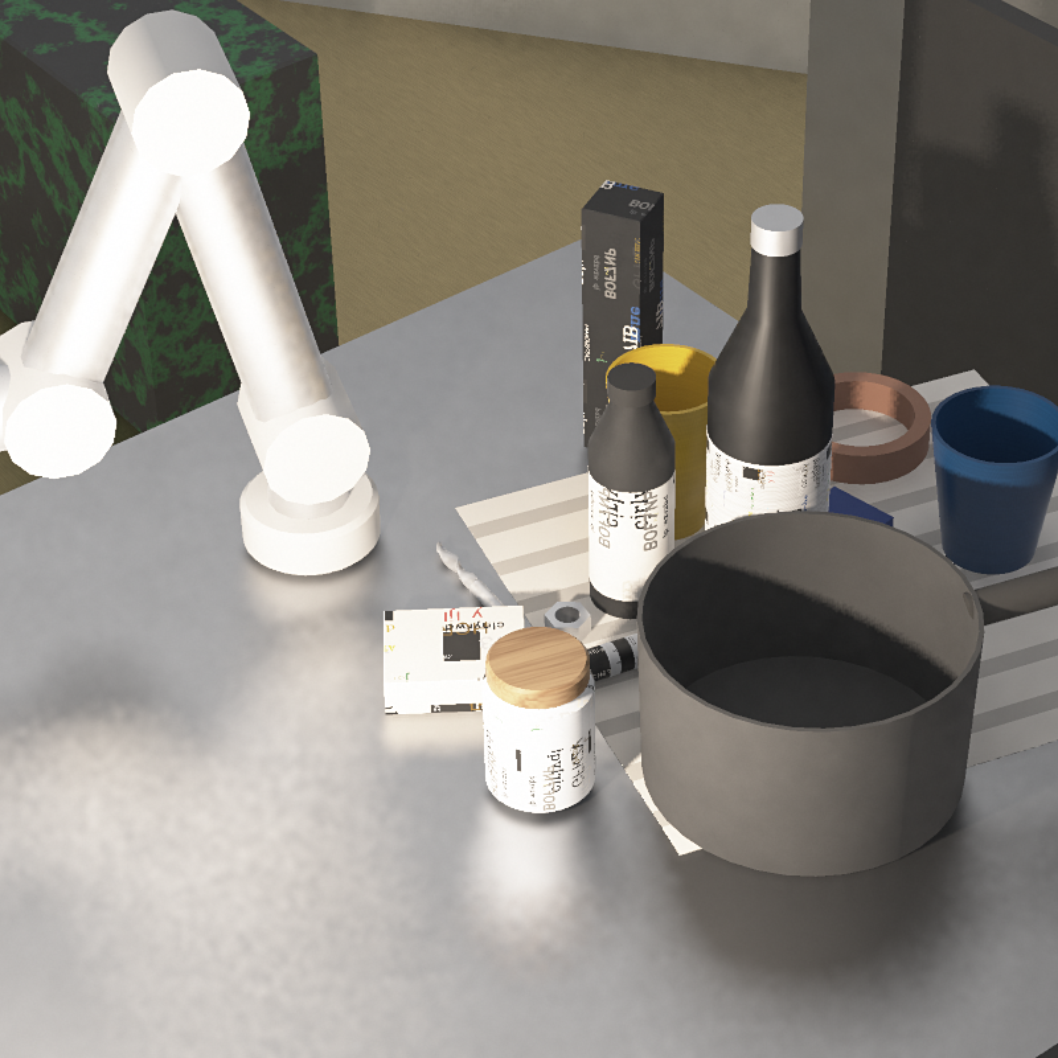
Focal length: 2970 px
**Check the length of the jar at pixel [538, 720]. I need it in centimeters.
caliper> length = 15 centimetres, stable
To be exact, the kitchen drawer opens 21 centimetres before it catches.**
15 centimetres.

